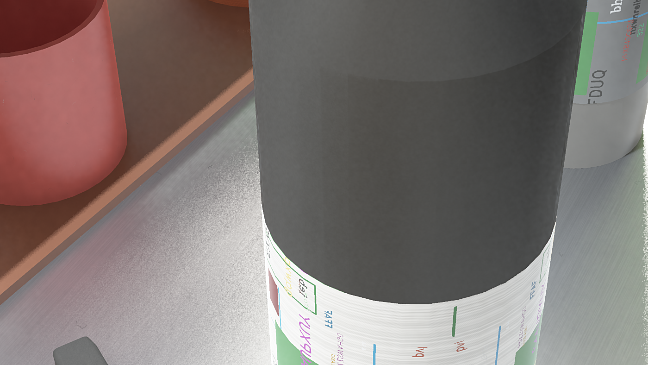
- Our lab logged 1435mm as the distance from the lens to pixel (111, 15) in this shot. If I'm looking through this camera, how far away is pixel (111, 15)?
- 1435mm.
